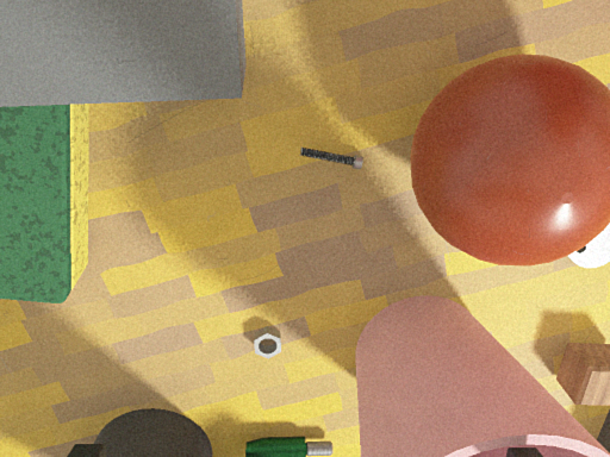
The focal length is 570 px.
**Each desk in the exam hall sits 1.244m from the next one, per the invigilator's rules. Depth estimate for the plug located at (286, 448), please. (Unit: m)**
Roughly 0.222m

